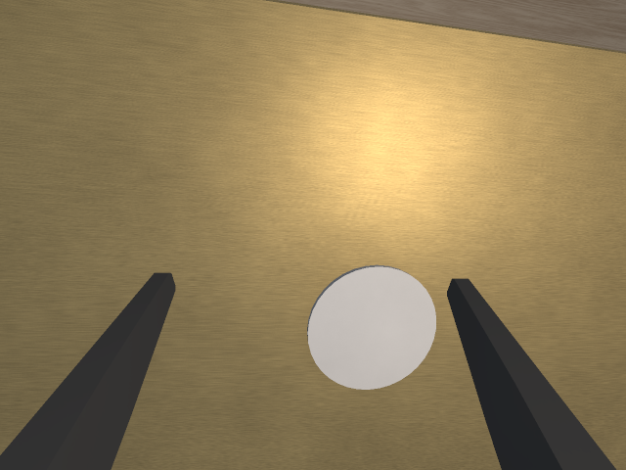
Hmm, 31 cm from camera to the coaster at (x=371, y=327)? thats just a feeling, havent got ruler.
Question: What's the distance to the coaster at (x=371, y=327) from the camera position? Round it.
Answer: 24 cm

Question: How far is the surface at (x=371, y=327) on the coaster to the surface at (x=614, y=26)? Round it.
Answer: 140 cm

